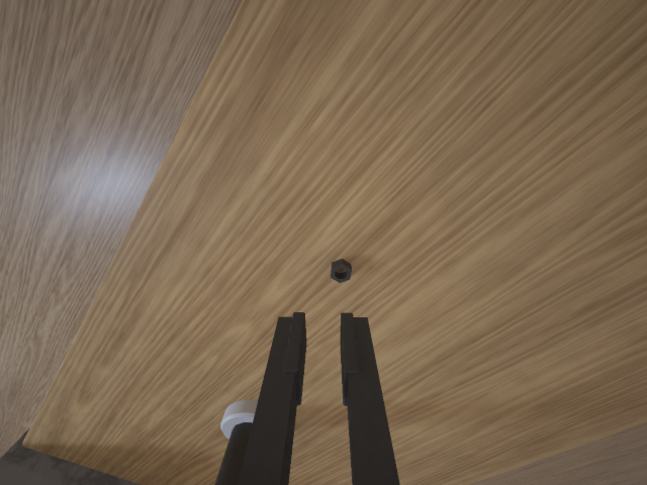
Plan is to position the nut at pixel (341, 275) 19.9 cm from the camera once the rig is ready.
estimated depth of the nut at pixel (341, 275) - 24.4 cm.
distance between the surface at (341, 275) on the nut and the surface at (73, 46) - 97.9 cm.
